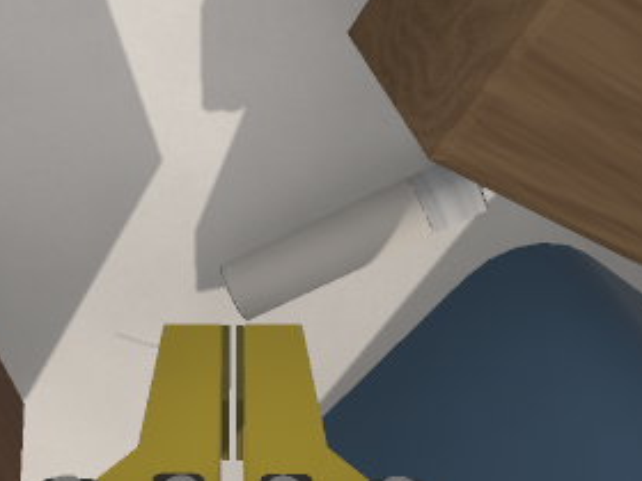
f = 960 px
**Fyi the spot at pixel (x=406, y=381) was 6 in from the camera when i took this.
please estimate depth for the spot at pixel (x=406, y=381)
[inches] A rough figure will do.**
6 in

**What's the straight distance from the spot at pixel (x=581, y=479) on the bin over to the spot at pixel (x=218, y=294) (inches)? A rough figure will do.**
approximately 2 in

